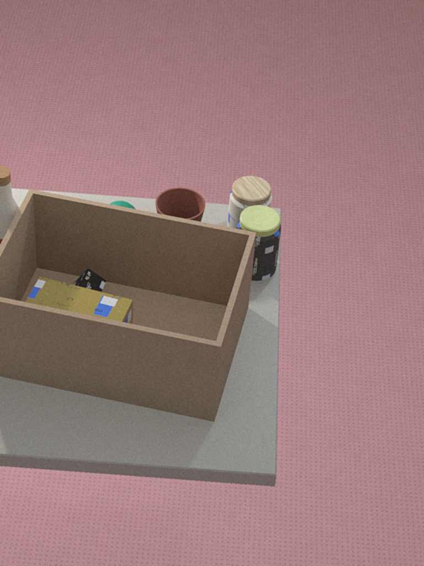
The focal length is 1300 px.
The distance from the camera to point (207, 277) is 7.1 ft.
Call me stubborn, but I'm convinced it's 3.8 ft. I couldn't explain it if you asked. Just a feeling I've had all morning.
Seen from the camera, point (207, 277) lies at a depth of 7.1 ft.
